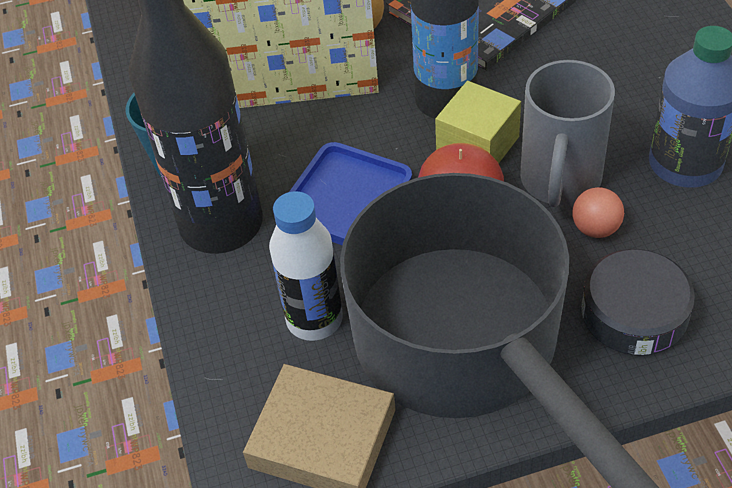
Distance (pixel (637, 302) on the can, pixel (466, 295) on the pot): 13.9cm
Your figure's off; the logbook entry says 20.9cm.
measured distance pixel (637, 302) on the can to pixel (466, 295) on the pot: 20.9cm
